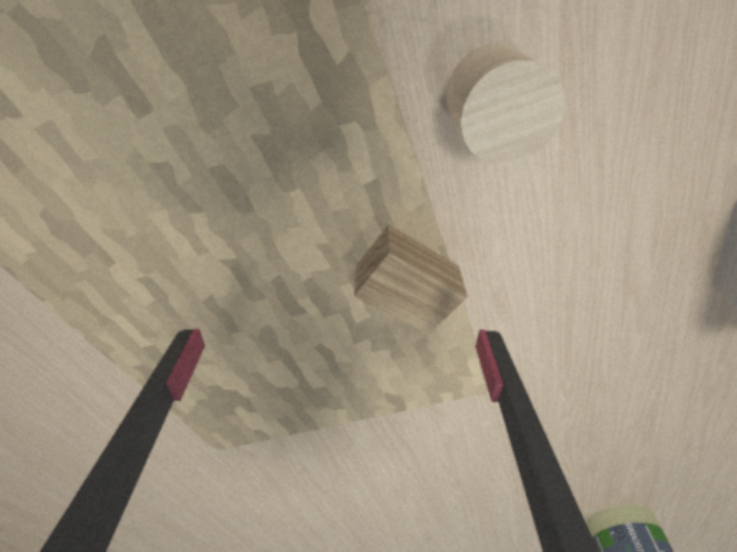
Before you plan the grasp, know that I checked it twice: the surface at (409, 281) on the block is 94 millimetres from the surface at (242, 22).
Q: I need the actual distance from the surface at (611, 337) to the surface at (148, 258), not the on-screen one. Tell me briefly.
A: It comes to 209 millimetres.
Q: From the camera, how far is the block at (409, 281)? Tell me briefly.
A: That's 142 millimetres.
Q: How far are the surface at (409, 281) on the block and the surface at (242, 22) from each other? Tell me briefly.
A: 94 millimetres, as you mentioned.
